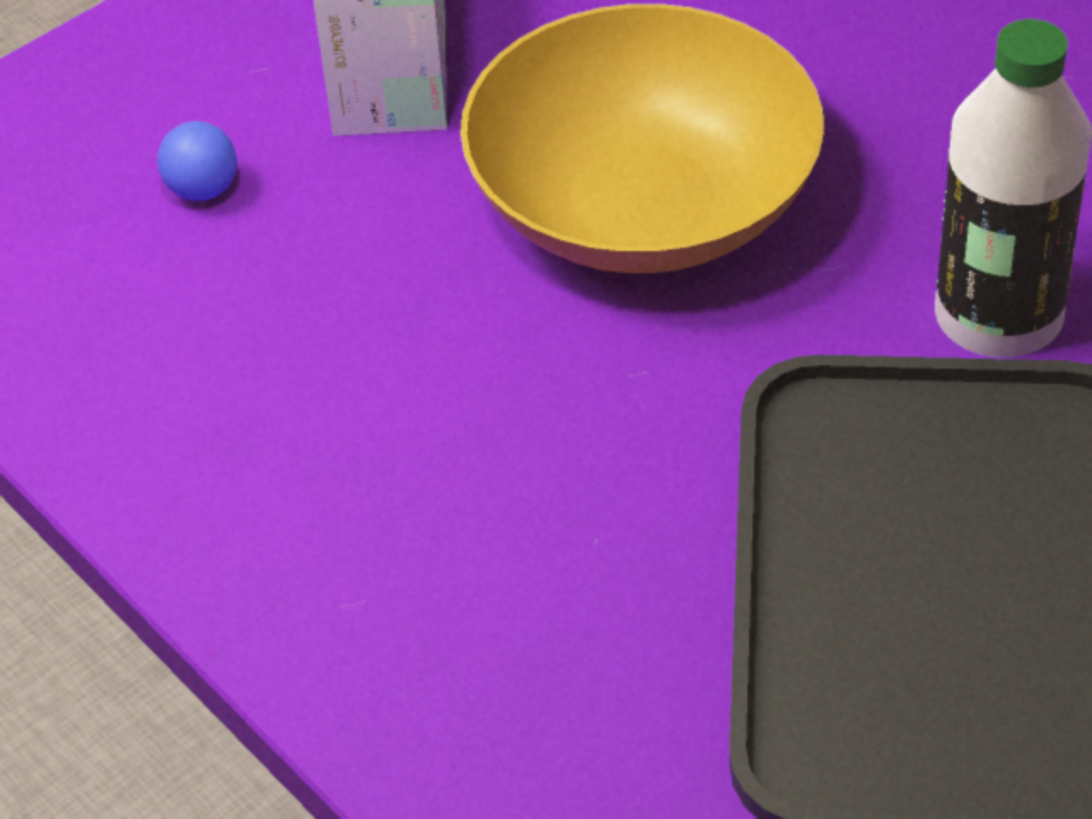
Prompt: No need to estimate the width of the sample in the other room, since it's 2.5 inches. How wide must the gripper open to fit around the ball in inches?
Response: approximately 1.5 inches

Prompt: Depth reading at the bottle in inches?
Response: approximately 45.6 inches

